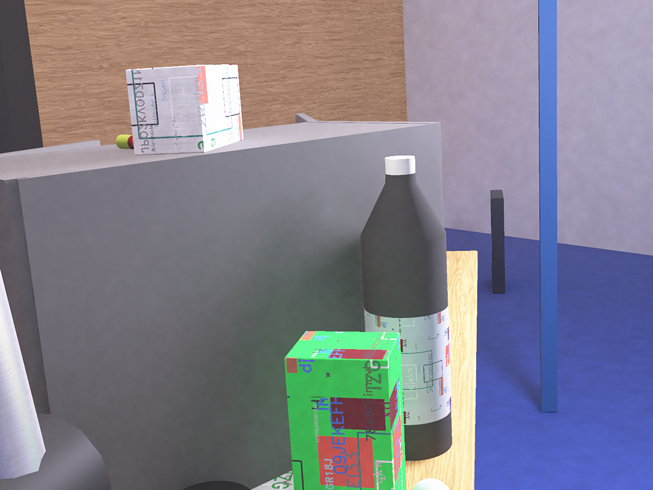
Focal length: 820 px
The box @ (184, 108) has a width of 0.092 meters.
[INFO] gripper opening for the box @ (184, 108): 0.092 meters
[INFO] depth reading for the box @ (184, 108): 0.882 meters
